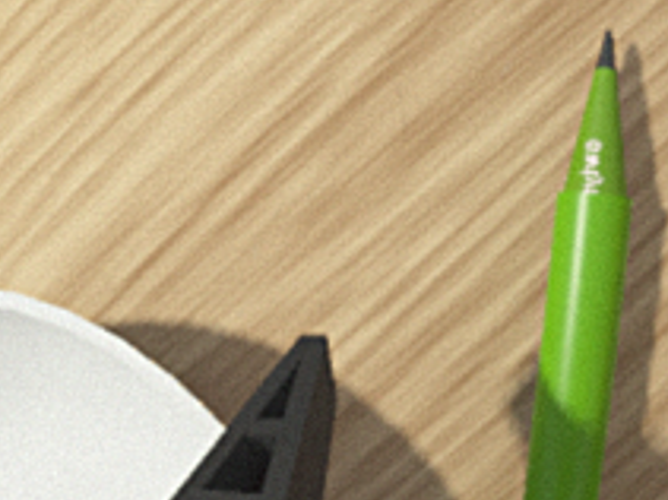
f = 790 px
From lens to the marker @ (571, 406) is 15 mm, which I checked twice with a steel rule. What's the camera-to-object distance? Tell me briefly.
About 14.7 centimetres, going by the photo. Is 15 mm a typo?

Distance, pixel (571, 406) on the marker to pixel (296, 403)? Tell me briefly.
~6.4 centimetres

